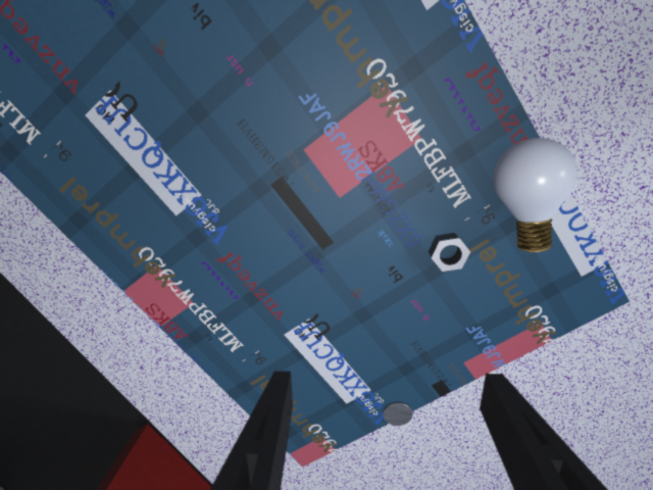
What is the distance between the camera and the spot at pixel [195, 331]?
about 25.5 centimeters
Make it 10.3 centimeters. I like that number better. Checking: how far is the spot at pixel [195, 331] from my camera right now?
about 25.5 centimeters
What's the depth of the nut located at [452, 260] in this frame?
about 22.1 centimeters
